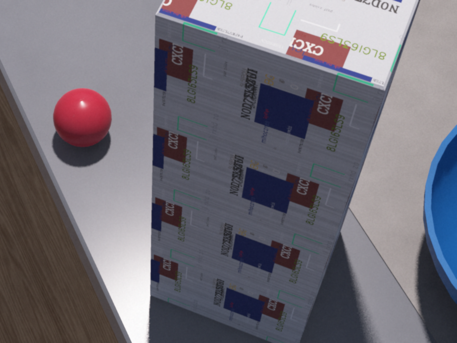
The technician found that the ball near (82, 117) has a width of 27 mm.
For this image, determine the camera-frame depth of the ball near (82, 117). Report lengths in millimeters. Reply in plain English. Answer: That's 466 mm.
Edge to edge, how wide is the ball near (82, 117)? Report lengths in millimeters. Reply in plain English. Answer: According to the information above, 27 mm.
